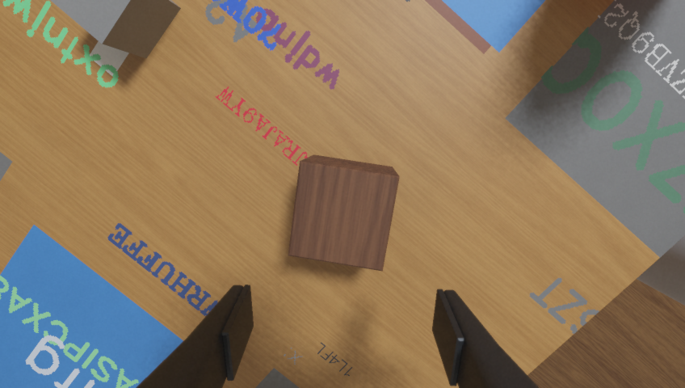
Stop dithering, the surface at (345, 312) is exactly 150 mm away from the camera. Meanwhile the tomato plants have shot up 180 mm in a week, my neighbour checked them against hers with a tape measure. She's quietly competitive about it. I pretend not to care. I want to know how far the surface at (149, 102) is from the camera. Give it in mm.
roughly 139 mm

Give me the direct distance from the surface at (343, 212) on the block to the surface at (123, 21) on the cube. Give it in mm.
roughly 95 mm

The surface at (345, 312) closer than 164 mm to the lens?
yes

